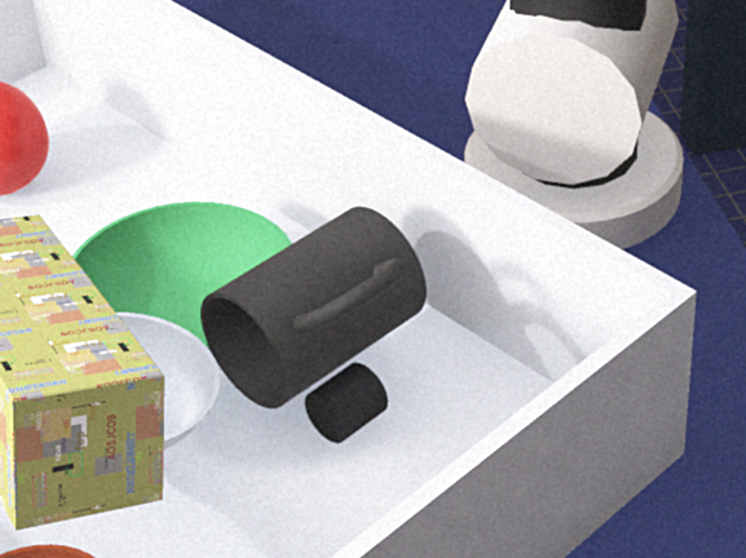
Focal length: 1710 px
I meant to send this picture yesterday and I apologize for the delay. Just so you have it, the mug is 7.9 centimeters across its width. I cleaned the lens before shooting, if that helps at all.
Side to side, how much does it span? 7.9 centimeters
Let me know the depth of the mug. 103.3 centimeters
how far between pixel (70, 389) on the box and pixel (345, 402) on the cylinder 25.2 centimeters
